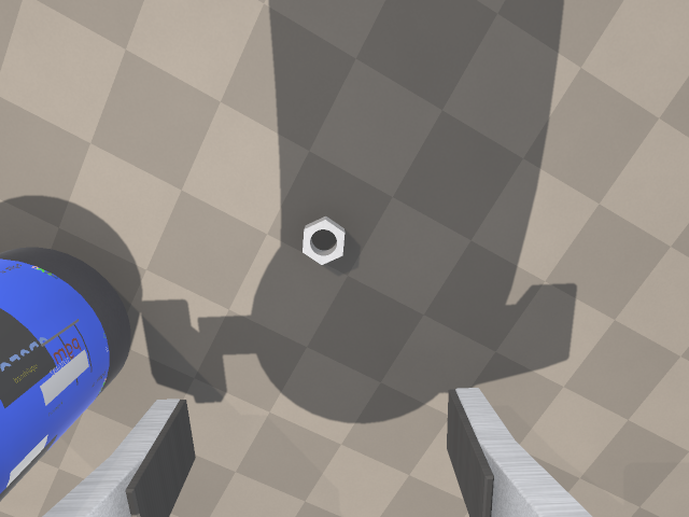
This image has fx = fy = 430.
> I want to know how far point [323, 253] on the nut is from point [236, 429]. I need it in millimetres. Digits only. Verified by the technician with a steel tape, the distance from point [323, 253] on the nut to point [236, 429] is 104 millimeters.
104
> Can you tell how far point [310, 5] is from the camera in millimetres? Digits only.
167
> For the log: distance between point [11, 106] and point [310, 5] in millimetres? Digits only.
128
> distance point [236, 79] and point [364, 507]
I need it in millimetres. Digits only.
222
